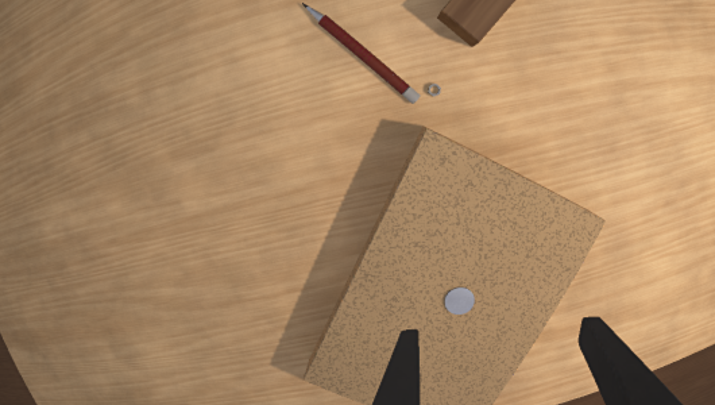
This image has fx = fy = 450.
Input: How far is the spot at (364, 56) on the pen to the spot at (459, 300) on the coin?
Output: 8.3 in
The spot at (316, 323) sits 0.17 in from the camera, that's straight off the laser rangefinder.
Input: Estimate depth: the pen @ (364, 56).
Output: 13.7 in
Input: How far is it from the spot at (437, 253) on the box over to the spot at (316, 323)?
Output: 5.6 in
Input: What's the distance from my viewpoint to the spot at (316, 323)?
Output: Roughly 16.3 in. The 0.17 in figure must have the wrong number or unit.
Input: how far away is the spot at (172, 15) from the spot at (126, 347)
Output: 13.7 in
